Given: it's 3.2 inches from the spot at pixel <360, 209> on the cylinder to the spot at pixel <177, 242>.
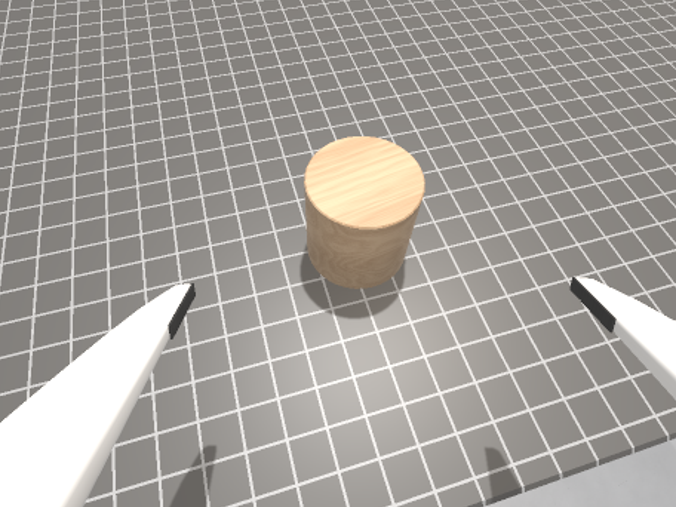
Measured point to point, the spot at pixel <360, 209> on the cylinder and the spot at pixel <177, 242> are 3.2 inches apart.
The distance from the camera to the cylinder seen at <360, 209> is 5.4 inches.
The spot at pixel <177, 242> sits 7 inches from the camera.
